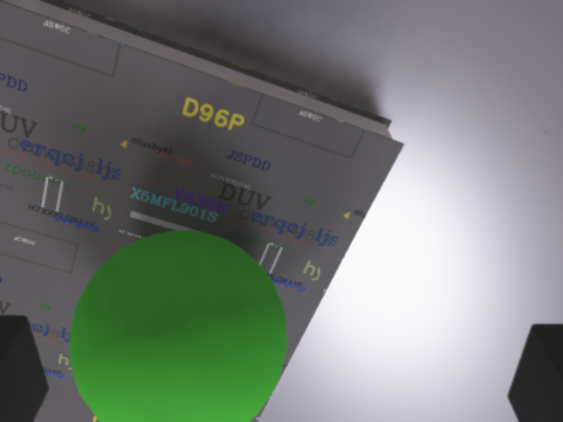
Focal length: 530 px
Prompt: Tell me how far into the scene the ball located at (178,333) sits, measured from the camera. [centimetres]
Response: 13.5 centimetres

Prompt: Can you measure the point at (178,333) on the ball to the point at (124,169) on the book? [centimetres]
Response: 6.5 centimetres

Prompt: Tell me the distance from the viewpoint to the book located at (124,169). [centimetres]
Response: 17.4 centimetres

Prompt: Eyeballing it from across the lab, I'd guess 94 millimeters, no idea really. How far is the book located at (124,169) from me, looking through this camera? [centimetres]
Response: 17.4 centimetres

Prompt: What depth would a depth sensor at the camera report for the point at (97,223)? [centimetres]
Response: 18.4 centimetres

